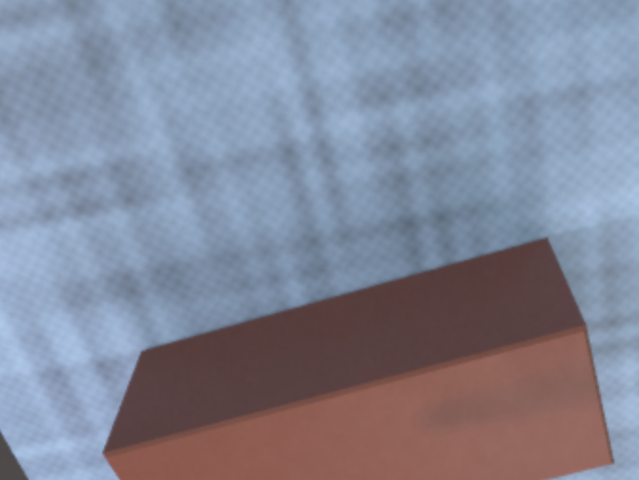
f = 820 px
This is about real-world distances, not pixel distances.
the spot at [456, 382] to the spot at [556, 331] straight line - 0.016 m
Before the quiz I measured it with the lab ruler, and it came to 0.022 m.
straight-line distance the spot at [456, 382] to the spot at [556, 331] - 0.022 m
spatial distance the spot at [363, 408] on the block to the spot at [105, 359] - 0.075 m
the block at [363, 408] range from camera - 0.163 m
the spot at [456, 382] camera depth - 0.159 m
